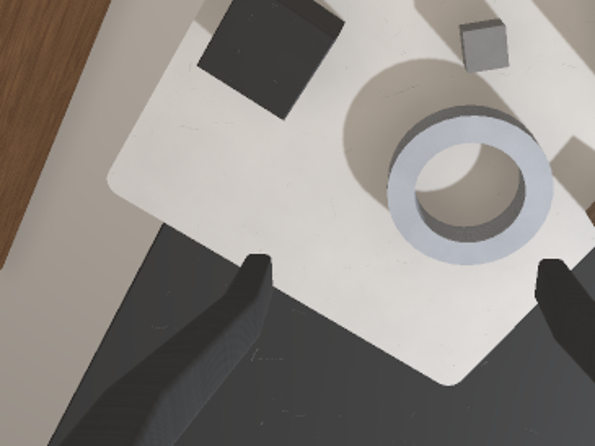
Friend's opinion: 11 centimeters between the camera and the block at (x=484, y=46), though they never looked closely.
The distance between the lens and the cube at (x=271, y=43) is 33.8 centimeters.
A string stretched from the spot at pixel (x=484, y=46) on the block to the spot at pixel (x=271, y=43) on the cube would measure 13 centimeters.
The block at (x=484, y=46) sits 34.9 centimeters from the camera.
